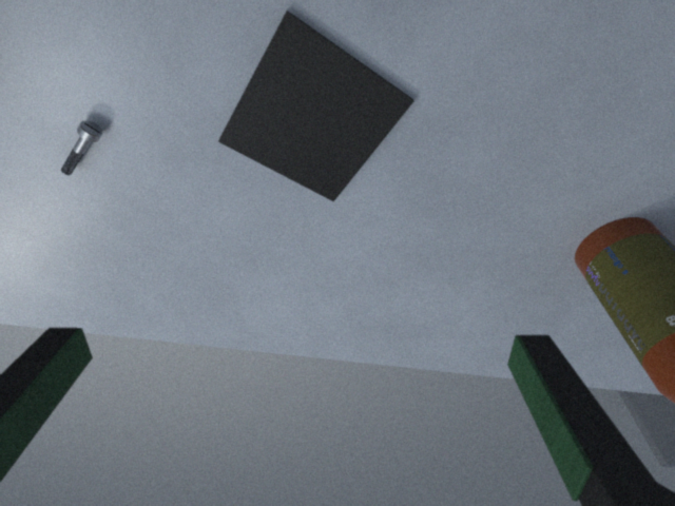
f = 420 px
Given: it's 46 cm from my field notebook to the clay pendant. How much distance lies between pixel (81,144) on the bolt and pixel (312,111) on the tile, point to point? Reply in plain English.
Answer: It's about 11 cm.
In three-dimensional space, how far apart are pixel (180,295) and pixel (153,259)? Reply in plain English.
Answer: ~3 cm
